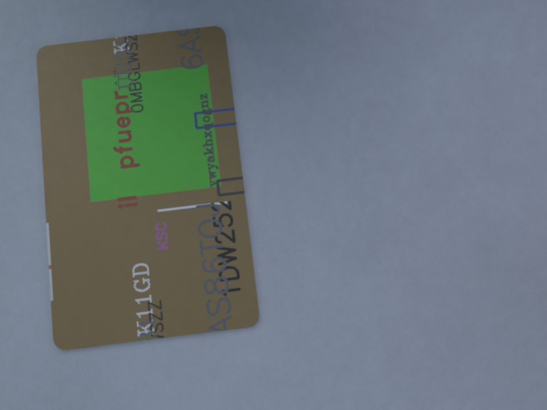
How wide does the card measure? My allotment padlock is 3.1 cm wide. The width of the card is 5.4 cm.
